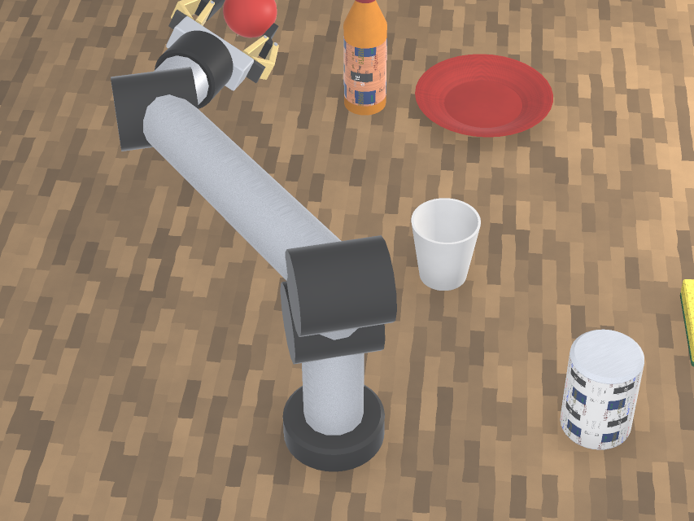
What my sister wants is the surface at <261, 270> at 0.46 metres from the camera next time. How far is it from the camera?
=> About 1.69 metres.
